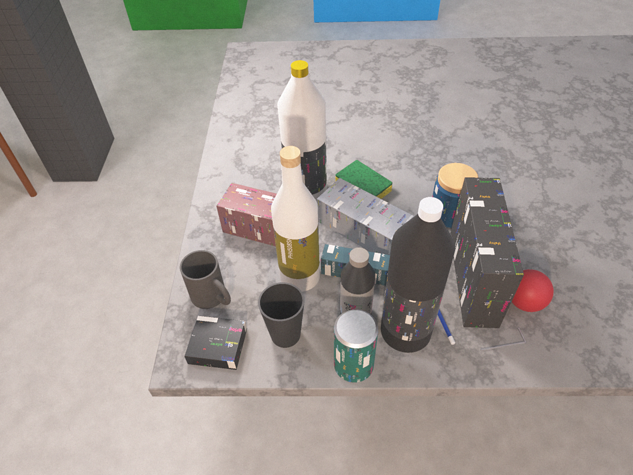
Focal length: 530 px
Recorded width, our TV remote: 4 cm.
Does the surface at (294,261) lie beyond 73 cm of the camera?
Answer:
yep
